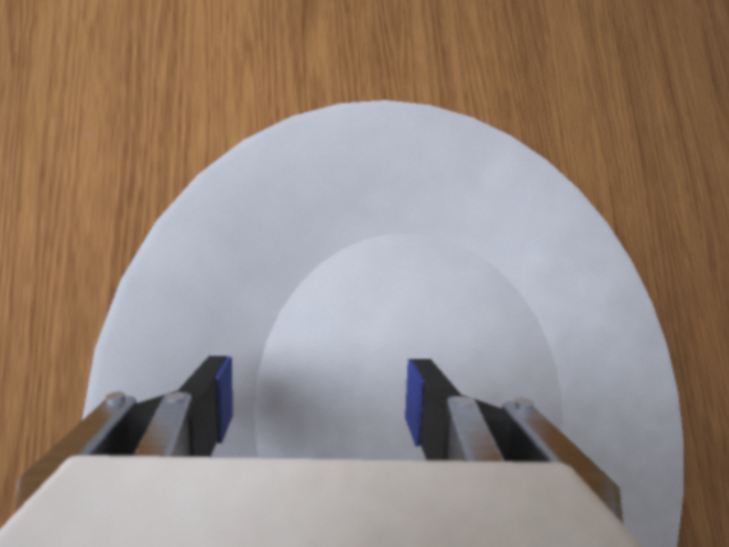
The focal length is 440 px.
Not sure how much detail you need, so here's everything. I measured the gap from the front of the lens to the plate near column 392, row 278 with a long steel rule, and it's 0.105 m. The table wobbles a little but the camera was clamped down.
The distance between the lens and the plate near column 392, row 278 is 0.105 m.
